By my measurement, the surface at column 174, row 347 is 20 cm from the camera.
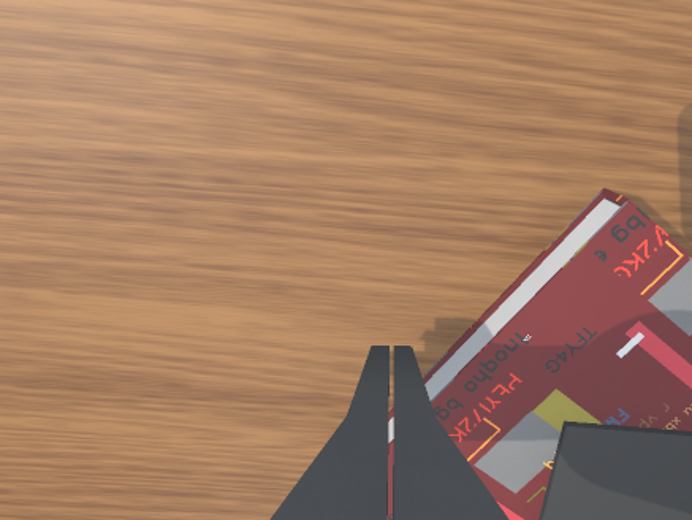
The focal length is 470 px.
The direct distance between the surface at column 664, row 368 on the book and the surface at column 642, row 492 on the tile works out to 5.5 cm.
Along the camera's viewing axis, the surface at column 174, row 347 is 20 cm out.
